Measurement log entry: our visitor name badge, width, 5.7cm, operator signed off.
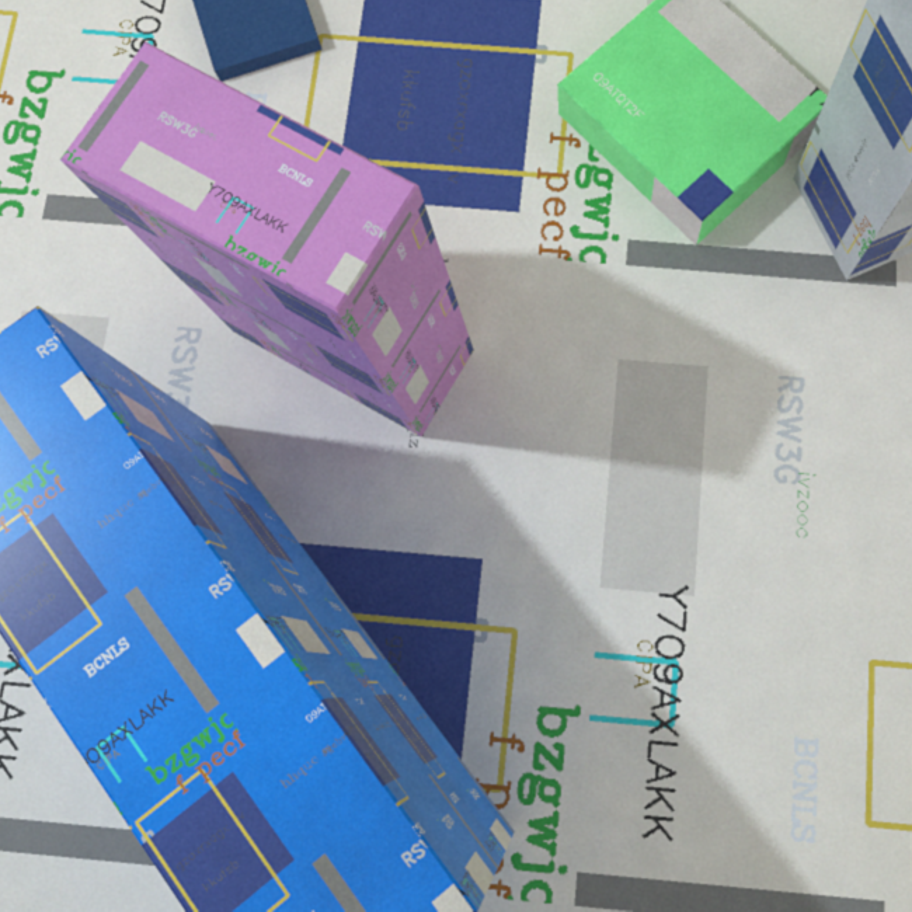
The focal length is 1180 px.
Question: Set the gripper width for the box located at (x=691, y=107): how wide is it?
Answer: Around 8.8cm

